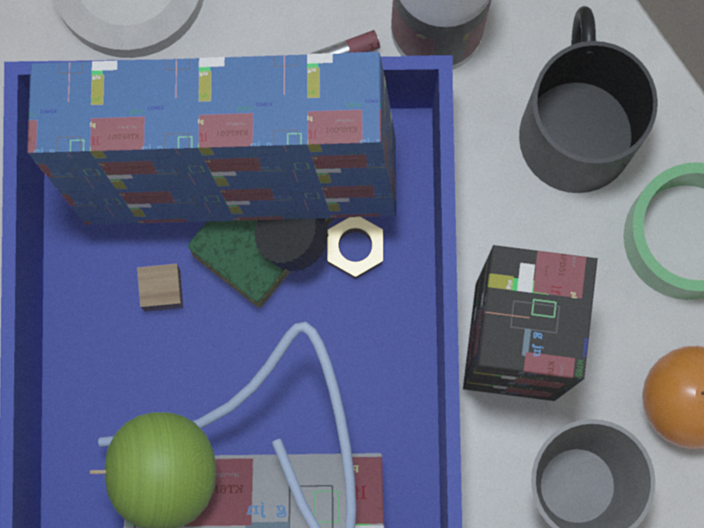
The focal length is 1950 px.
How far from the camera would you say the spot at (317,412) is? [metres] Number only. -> 1.386
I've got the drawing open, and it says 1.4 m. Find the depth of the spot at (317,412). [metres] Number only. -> 1.4
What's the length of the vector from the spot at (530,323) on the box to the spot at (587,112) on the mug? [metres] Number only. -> 0.26
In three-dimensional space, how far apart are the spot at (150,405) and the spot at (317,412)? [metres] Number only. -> 0.12
